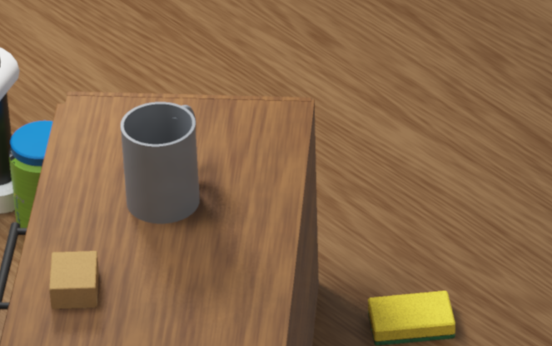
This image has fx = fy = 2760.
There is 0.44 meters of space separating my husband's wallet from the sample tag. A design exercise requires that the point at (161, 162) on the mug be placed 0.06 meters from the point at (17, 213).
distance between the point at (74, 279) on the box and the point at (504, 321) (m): 0.62
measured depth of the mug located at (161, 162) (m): 2.93
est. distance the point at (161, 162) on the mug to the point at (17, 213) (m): 0.51
